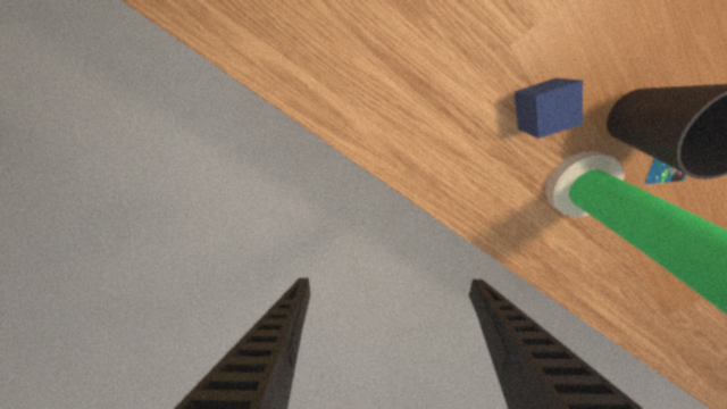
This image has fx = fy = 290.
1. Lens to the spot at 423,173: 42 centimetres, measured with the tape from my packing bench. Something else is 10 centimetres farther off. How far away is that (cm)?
52 centimetres
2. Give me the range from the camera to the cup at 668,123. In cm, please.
29.9 centimetres
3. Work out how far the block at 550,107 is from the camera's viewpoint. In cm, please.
33 centimetres
